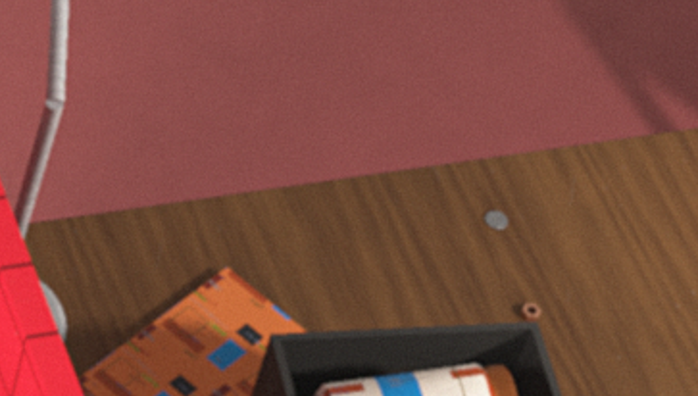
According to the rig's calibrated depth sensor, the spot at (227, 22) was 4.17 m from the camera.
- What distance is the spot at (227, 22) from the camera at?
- 4.17 m
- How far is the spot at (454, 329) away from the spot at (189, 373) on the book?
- 0.25 m
